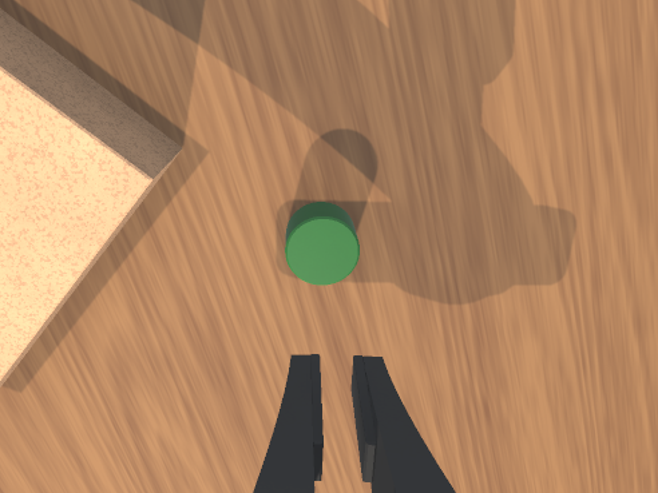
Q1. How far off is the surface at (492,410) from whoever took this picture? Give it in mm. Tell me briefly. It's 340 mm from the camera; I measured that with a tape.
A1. The depth is 340 mm.

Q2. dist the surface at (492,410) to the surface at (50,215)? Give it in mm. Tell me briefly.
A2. I get 273 mm.

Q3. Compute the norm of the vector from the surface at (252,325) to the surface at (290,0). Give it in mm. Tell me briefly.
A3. 173 mm

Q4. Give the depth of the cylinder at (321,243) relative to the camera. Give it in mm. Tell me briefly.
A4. 264 mm.

